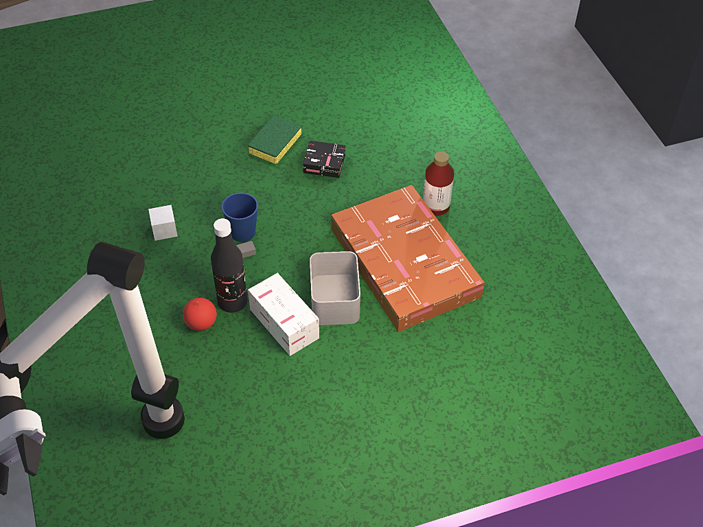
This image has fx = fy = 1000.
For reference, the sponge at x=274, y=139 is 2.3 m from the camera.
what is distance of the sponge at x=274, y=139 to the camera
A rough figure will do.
The answer is 2.3 m.
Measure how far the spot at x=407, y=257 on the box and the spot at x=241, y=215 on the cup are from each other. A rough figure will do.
It comes to 0.4 m.
